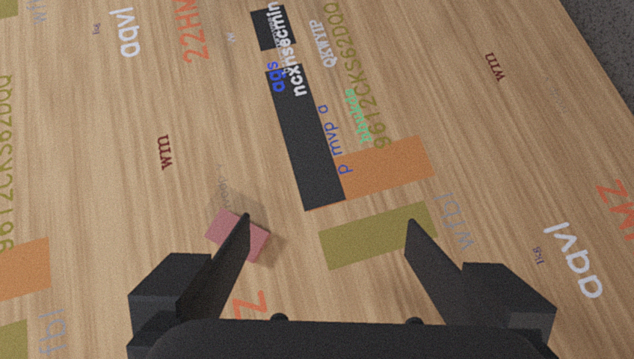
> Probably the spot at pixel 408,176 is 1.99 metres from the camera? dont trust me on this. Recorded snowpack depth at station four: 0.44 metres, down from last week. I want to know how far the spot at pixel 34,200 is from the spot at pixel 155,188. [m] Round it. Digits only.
0.1
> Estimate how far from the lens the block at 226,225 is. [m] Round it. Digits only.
0.23
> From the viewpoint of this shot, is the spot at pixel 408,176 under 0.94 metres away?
Yes.
